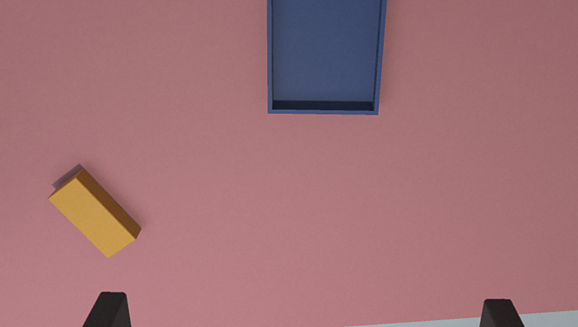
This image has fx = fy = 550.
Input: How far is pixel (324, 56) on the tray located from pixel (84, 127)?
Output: 190 mm
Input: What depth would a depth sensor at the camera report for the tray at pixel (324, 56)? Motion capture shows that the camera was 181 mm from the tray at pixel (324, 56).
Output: 181 mm
